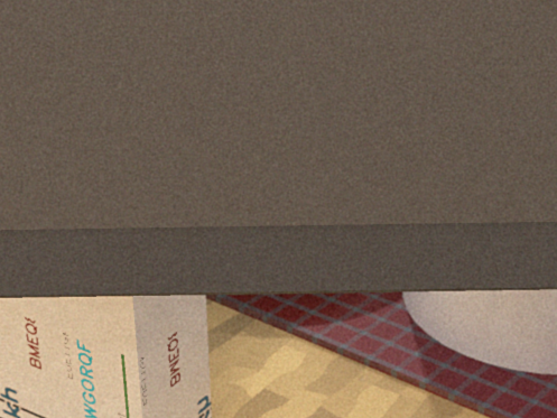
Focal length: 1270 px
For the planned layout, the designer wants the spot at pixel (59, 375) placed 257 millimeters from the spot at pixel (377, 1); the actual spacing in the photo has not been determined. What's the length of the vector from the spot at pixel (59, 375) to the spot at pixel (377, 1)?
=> 193 millimeters.
